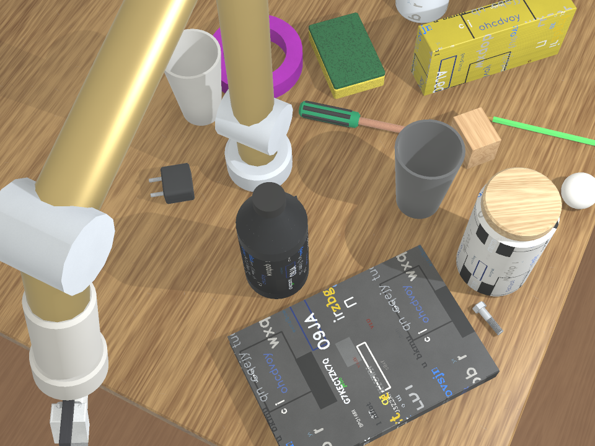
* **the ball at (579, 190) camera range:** 34.1 in
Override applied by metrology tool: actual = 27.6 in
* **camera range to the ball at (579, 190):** 27.6 in
